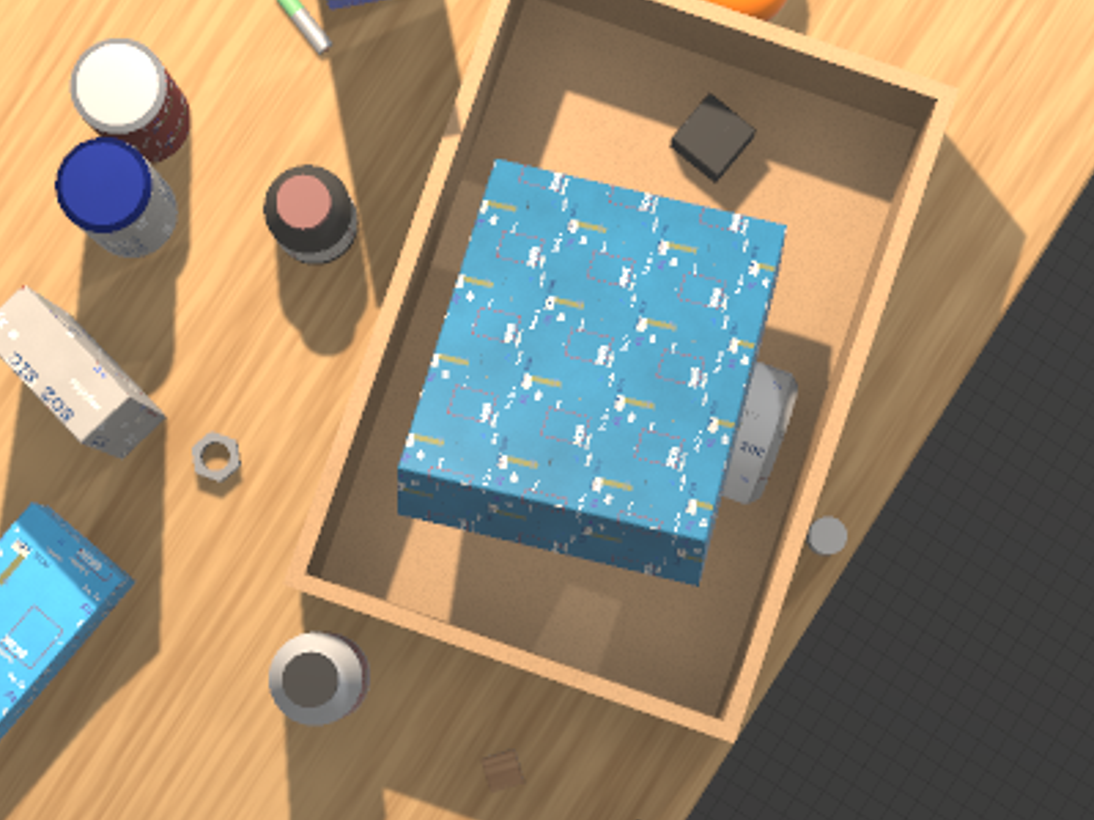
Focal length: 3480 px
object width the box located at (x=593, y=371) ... 0.17 m
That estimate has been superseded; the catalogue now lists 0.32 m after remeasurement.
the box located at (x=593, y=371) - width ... 0.32 m
